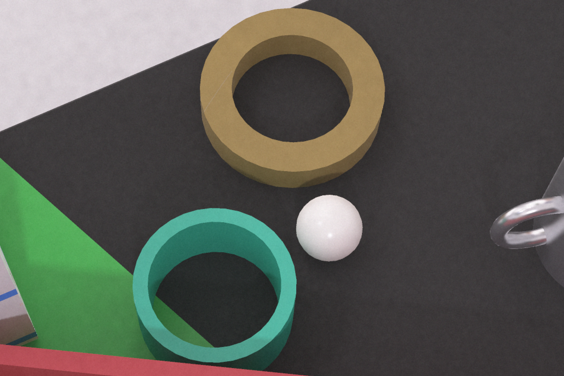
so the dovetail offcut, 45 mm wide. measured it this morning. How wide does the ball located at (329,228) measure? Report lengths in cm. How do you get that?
Distance from the camera ≈ 77.5 cm
Opposite edges: (296, 228), (362, 228)
Size in the image = 362 - 296 = 66 px
Focal length ≈ 1310 px
Physical size = distance from the camera · size in the image / focal length = 77.5 · 66 / 1310 = 3.9 cm
